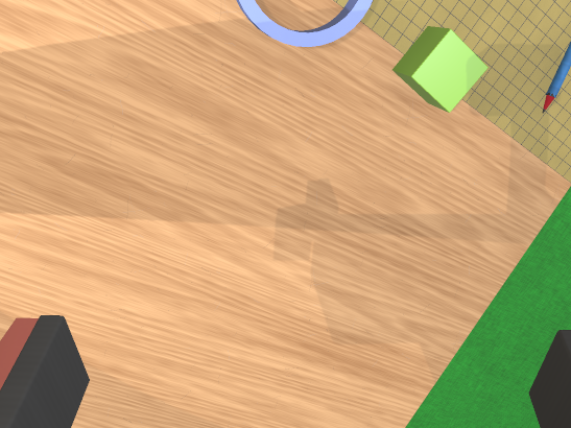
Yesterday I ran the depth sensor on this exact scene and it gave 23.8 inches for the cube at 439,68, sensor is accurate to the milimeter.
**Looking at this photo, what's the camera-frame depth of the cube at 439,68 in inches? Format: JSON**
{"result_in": 23.8}

